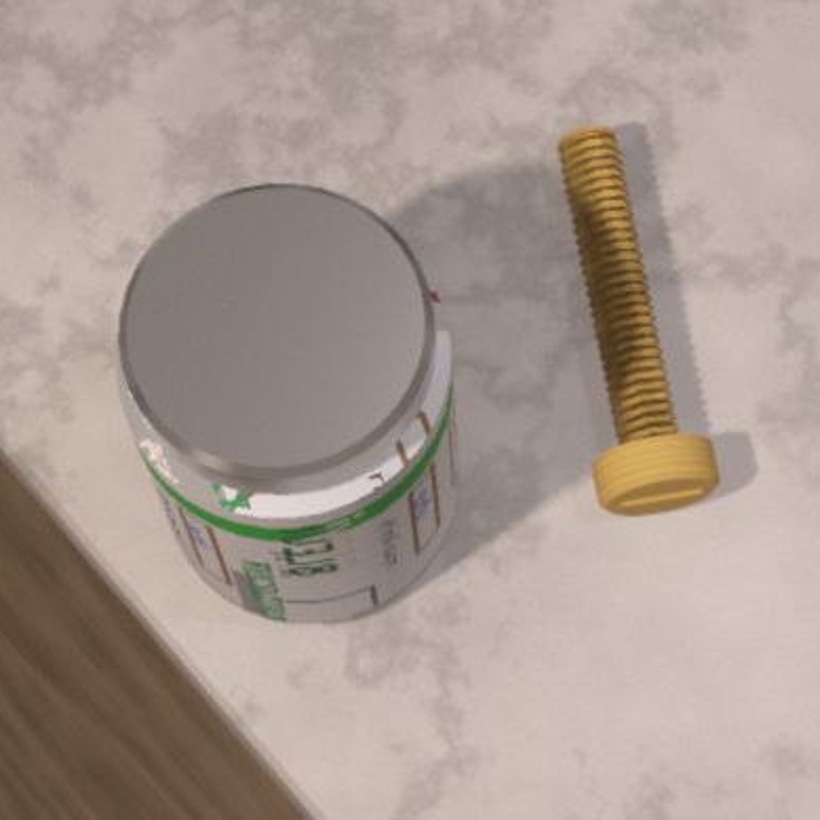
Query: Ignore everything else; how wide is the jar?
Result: ~70 mm
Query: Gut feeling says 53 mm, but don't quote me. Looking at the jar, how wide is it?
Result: ~70 mm
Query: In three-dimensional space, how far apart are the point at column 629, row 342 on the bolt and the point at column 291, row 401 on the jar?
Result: ~129 mm
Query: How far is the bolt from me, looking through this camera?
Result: ~672 mm
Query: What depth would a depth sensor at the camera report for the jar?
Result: ~570 mm
